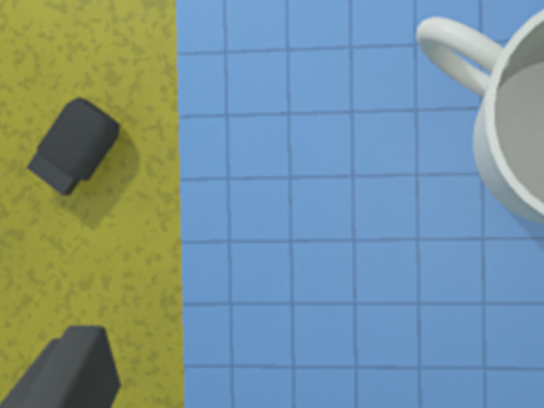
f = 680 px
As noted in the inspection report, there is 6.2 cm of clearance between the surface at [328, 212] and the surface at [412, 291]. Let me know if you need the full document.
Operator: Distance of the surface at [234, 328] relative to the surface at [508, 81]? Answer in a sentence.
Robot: From the surface at [508, 81] to the surface at [234, 328] it is 19.7 cm.
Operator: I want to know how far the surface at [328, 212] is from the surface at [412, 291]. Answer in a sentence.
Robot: The straight-line distance between the surface at [328, 212] and the surface at [412, 291] is 6.2 cm.
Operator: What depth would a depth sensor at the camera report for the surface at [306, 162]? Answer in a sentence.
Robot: Seen from the camera, the surface at [306, 162] lies at a depth of 37 cm.
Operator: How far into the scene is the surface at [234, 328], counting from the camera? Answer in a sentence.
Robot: The surface at [234, 328] has a depth from the camera of 37.9 cm.
